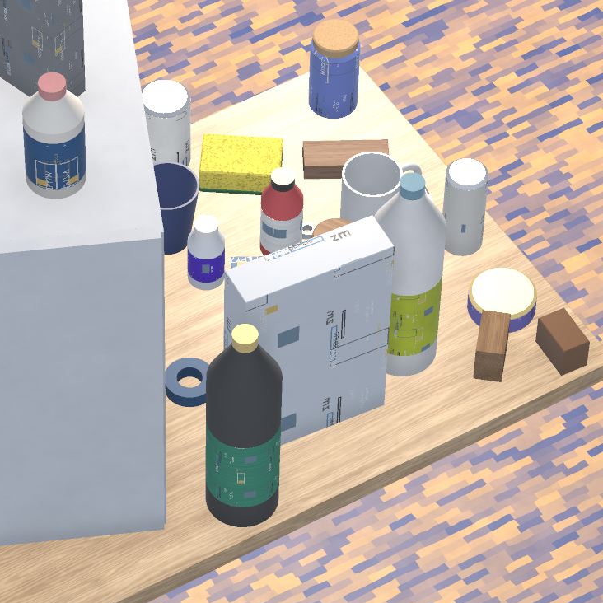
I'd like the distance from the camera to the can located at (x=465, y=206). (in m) 4.51
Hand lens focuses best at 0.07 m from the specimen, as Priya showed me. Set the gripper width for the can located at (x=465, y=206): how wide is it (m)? 0.05
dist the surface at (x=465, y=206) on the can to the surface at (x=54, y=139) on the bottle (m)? 0.81
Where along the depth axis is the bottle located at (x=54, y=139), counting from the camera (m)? 3.89
